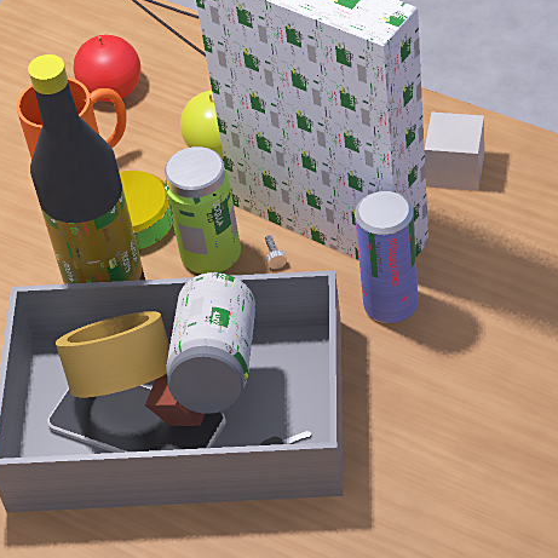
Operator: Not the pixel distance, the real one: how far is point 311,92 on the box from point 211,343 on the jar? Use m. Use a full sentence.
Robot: Taking depth into account, point 311,92 on the box and point 211,343 on the jar are 0.25 metres apart.
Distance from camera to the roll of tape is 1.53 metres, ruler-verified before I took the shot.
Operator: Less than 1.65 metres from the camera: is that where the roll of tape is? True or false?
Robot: true
